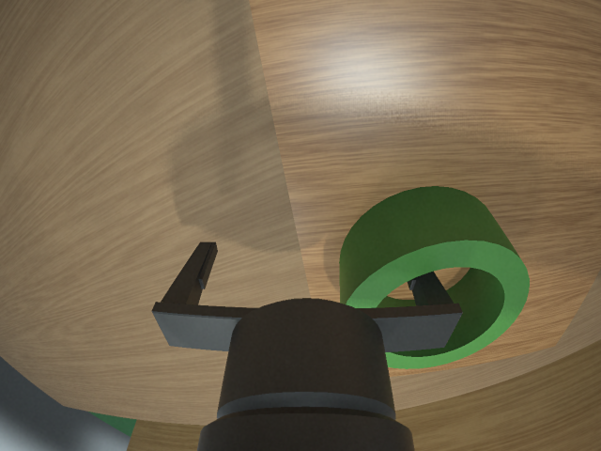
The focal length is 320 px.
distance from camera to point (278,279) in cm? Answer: 20.9 cm
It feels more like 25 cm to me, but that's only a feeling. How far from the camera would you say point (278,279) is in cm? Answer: 20.9 cm
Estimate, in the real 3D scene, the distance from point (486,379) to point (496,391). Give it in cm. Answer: 30.7 cm
